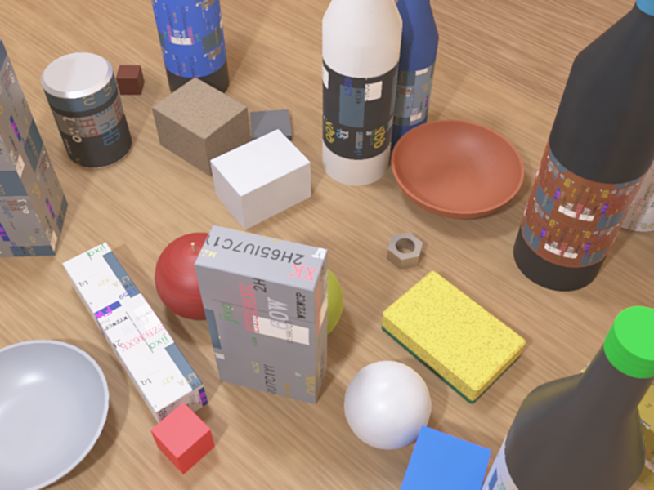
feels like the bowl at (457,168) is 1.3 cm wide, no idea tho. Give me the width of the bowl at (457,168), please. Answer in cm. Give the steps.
Depth ≈ 79.5 cm
Edge pixels: (392, 169), (523, 169)
Apparent size = 523 - 392 = 131 px
Focal length ≈ 730 px
True size = depth · apparent size / focal length = 79.5 · 131 / 730 = 14.3 cm
